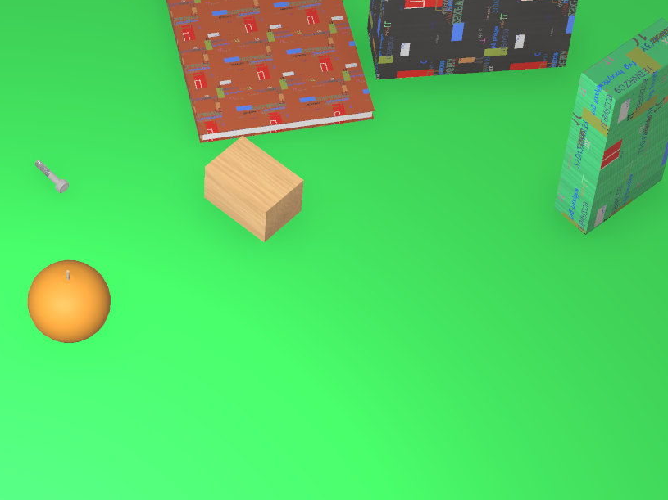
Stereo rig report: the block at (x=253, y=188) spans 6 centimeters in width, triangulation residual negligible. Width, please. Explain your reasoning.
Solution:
True size = 6.0 cm (as stated)
There's nothing to calculate: the width is 6.0 cm.
